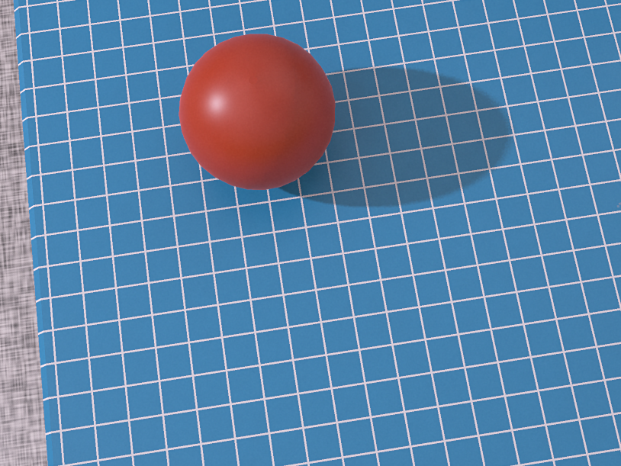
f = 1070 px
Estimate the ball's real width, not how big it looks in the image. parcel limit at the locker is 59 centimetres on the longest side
approximately 4.1 centimetres
